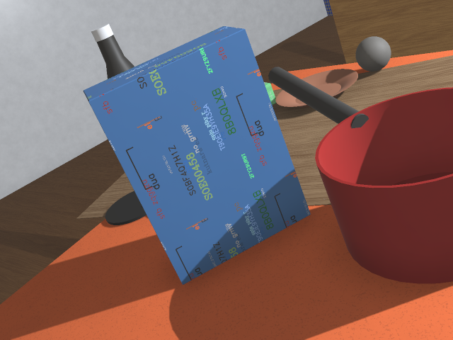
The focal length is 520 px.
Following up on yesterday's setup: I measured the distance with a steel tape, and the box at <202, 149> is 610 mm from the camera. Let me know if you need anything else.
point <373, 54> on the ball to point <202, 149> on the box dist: 560 mm
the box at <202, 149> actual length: 267 mm
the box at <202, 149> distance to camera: 610 mm
